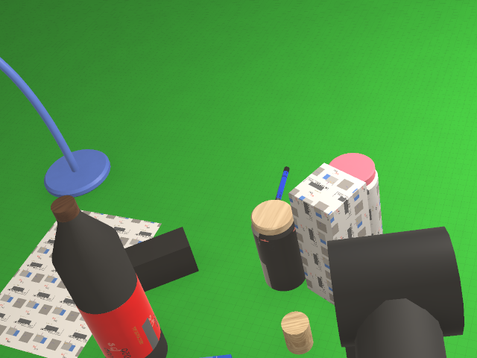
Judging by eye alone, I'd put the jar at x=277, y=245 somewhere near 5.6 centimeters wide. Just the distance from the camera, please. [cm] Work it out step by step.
Real size ≈ 6.0 cm
Opposite edges: (257, 249), (297, 241)
Size in pixels = √((297 − 257)² + (249 − 241)²) = 41 px
Focal length ≈ 680 px
Depth = focal length × real size / size in pixels = 680 × 6.0 / 41 = 99.5 cm
